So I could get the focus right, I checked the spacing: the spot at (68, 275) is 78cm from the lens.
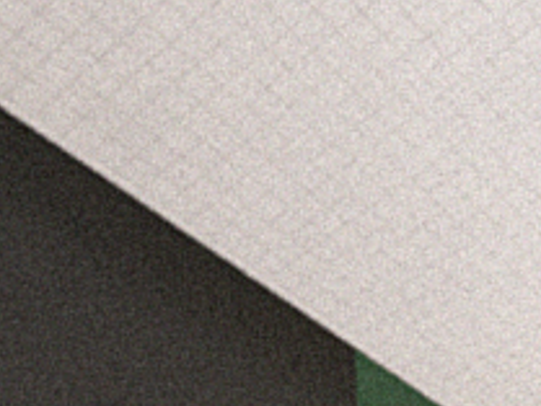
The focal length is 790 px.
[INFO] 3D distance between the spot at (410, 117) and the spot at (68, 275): 44.1cm
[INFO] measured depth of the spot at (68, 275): 78cm
